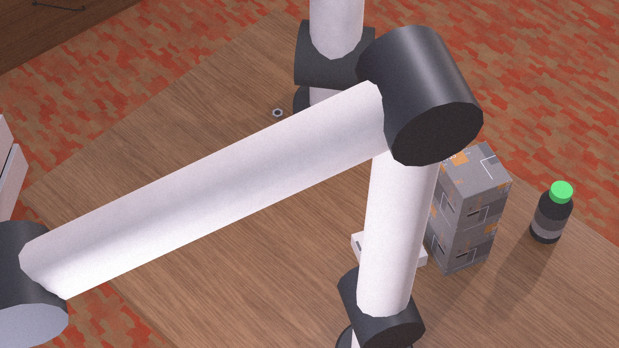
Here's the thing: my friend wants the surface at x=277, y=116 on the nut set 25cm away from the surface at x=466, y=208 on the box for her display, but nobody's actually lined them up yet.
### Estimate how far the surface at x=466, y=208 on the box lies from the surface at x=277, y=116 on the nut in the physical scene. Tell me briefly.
The distance is about 41.6cm.

